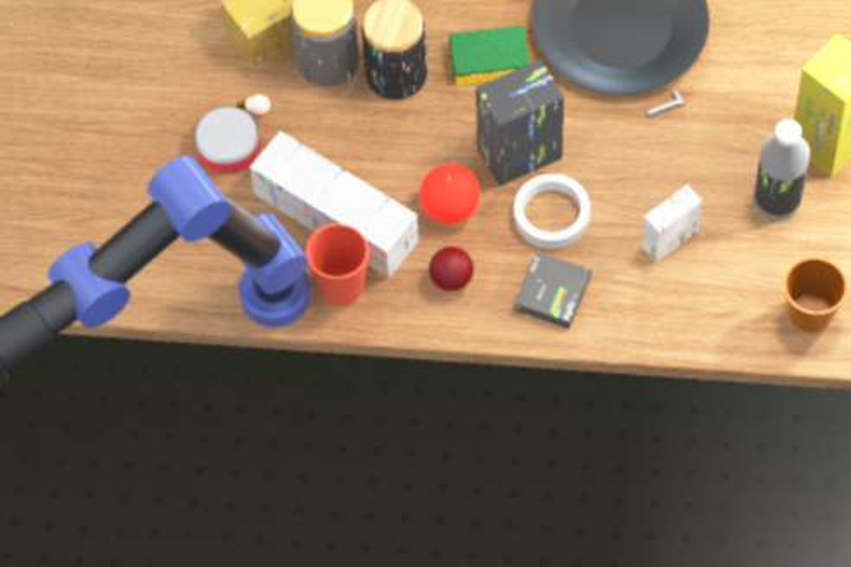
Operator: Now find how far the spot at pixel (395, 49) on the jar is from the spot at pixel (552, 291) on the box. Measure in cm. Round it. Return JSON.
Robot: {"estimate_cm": 37}
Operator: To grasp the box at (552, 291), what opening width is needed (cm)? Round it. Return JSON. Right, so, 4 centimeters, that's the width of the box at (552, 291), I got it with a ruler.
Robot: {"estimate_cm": 4}
